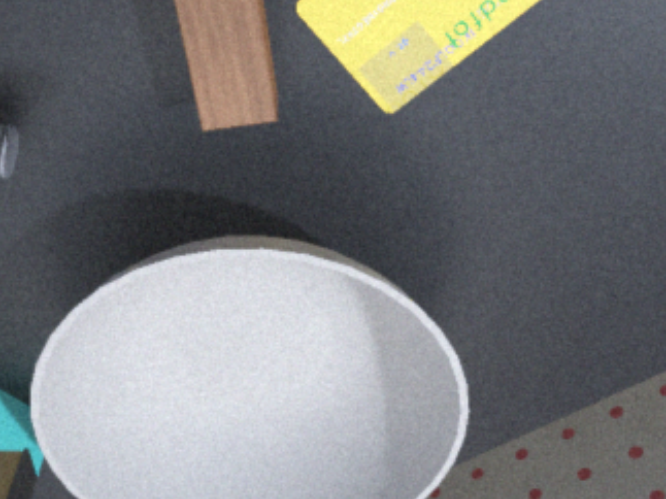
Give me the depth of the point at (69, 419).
about 32 cm

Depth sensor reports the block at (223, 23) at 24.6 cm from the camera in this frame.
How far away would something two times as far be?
49.2 cm

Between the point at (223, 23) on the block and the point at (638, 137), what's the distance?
about 16.4 cm

